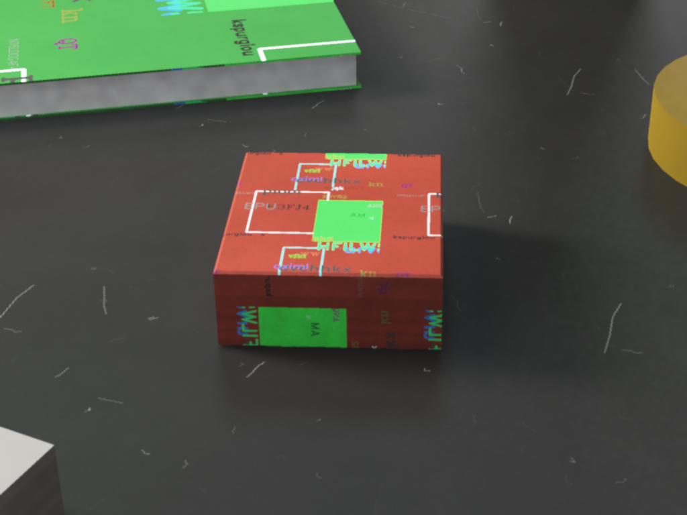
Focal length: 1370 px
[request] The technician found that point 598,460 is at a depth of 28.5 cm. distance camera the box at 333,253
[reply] about 31.9 cm
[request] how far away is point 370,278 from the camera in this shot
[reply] about 31.1 cm
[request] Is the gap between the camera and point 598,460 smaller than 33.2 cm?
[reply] yes
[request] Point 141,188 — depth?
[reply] about 39.3 cm
